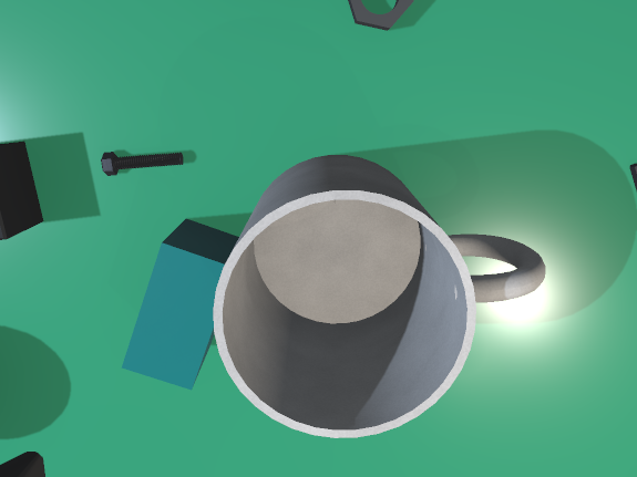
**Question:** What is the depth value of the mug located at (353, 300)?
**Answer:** Roughly 311mm.

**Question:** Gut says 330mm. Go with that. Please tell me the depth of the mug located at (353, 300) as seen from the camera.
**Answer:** Roughly 311mm.

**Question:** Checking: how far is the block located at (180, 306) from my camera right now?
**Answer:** Roughly 265mm.

